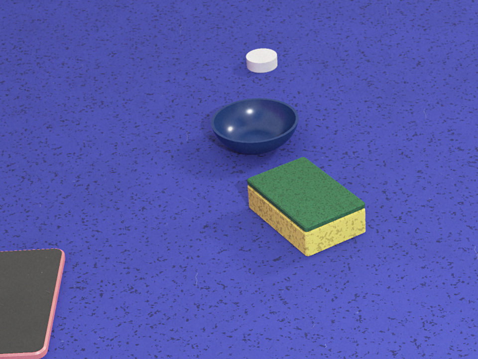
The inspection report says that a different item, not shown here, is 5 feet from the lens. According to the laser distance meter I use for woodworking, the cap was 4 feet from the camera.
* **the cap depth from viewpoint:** 4 feet
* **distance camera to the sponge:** 3 feet
